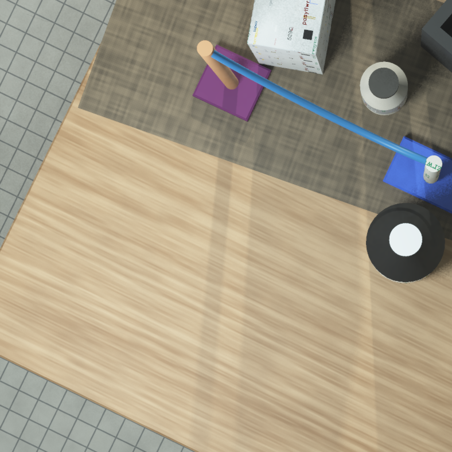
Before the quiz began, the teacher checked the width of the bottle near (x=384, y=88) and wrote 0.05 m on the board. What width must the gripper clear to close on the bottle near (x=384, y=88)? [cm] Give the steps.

Actual size = 5.0 cm (your figure)
There's nothing to calculate: the width is 5.0 cm.
